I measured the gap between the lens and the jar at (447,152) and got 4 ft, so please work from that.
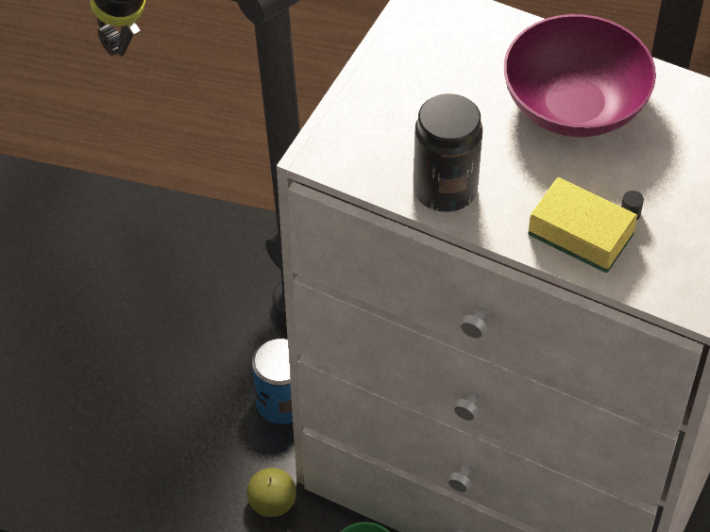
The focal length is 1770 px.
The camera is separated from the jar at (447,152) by 4 ft.
